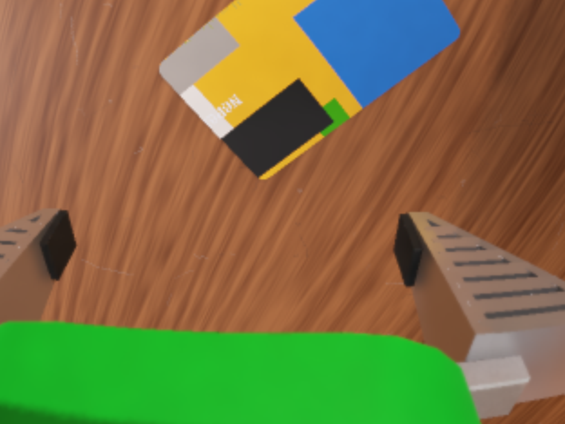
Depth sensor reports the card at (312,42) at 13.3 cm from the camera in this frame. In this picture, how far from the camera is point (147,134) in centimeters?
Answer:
14.5 cm.
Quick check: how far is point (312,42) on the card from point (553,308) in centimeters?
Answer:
9.8 cm
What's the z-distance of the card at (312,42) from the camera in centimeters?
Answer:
13.3 cm from the camera.
